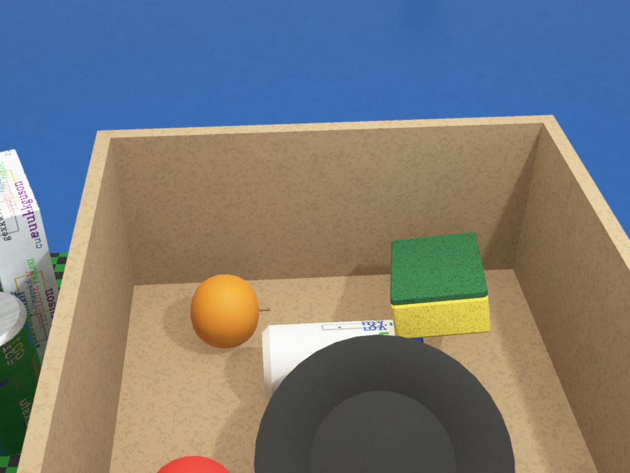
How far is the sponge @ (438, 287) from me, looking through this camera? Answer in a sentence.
The distance from the camera to the sponge @ (438, 287) is 25.9 inches.
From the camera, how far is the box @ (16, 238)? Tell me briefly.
Measured from the camera, the box @ (16, 238) is 24.1 inches away.
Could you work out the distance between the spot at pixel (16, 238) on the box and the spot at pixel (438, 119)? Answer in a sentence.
The distance from the spot at pixel (16, 238) on the box to the spot at pixel (438, 119) is 14.4 inches.
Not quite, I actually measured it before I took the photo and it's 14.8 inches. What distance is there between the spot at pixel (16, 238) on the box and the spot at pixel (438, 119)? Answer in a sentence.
In the real scene, the spot at pixel (16, 238) on the box and the spot at pixel (438, 119) are separated by 14.8 inches, point to point.
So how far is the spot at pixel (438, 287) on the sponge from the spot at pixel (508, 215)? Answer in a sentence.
A string stretched from the spot at pixel (438, 287) on the sponge to the spot at pixel (508, 215) would measure 7.1 inches.
